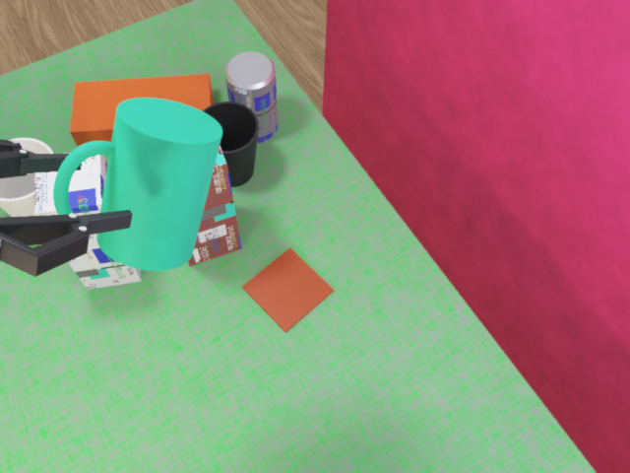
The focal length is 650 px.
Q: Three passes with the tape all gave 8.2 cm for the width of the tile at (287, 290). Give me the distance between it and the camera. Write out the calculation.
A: True span = 8.2 cm (given)
Edge pixels: (264, 311), (310, 267)
Apparent span = √((310 − 264)² + (311 − 267)²) = 64 px
Distance from the camera = focal length × true span ÷ apparent span = 650 × 8.2 ÷ 64 = 83.3 cm
